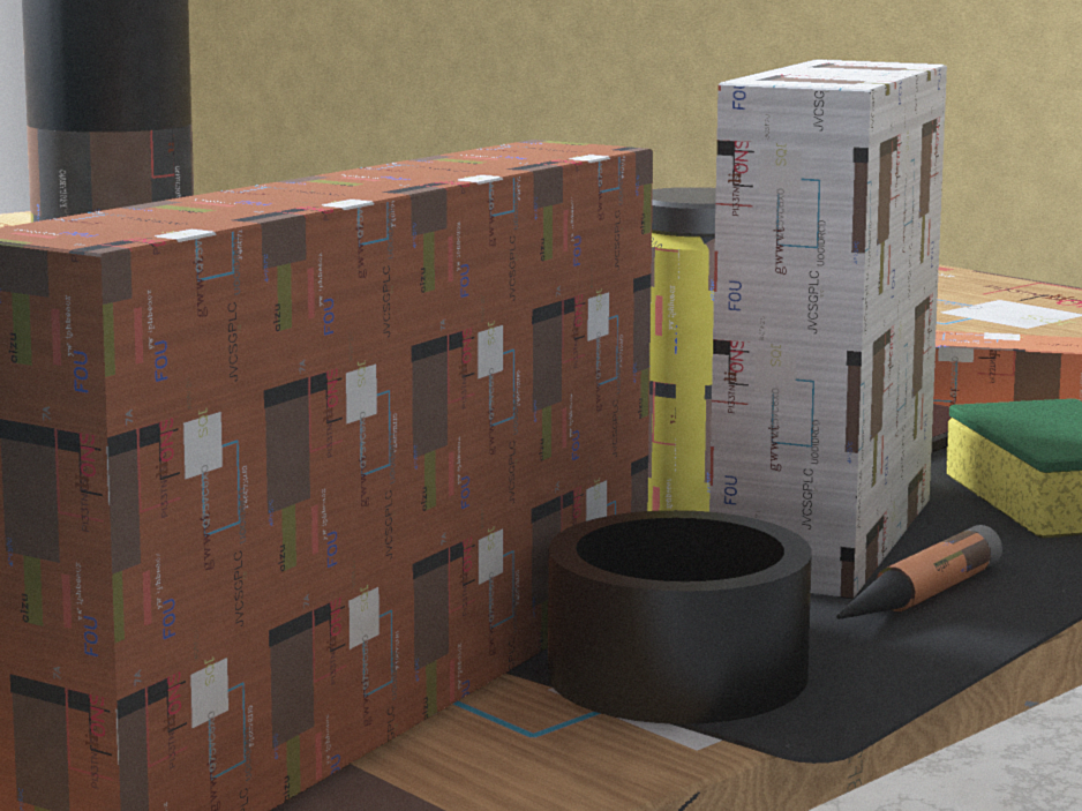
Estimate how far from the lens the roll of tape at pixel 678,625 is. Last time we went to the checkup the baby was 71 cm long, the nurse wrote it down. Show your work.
Actual size ≈ 9.3 cm
Endpoints: (548, 617), (809, 617)
Size in the image = 809 - 548 = 261 px
Focal length ≈ 2030 px
Depth = focal length × actual size / size in the image = 2030 × 9.3 / 261 = 72.3 cm
